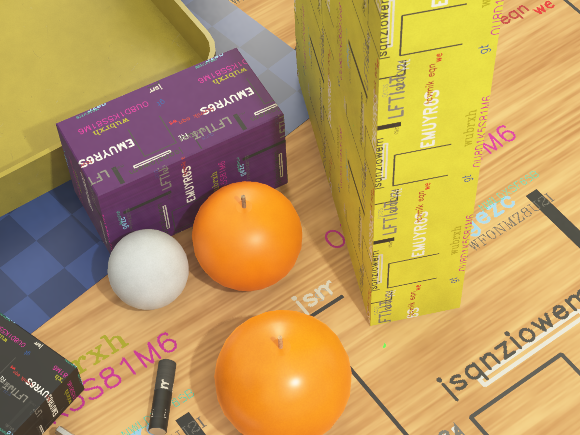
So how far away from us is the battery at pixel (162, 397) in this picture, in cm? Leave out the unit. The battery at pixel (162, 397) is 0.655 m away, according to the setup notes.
65.5
